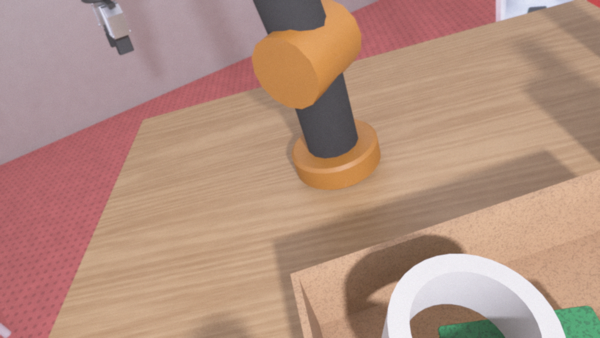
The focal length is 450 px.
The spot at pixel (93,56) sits 107.1 inches from the camera.
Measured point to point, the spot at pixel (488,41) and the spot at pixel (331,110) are 14.9 inches apart.
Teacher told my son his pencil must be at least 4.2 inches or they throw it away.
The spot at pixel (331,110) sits 20 inches from the camera.
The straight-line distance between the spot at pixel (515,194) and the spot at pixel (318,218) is 8.4 inches.
